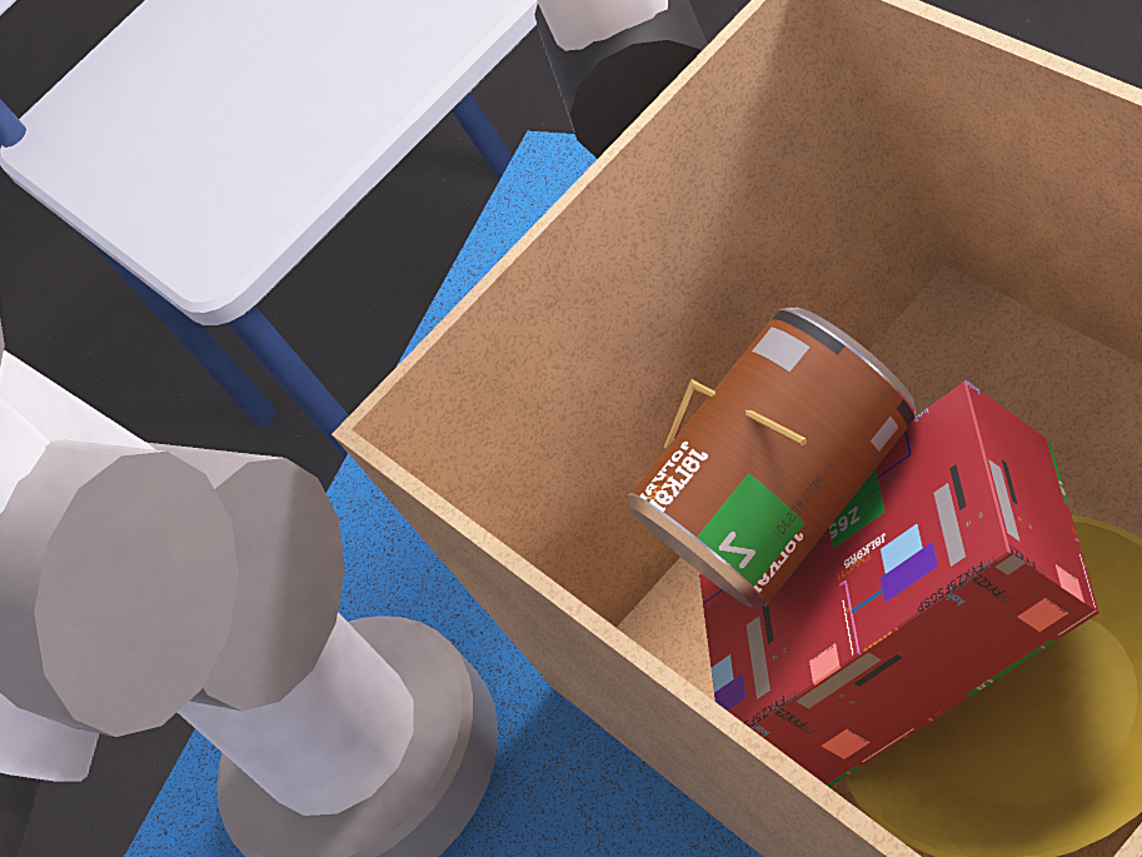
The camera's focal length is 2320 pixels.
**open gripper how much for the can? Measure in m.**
0.072

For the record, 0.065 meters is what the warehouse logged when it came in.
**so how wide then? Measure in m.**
0.065

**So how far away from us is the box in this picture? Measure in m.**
0.842

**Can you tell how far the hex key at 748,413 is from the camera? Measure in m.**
0.858

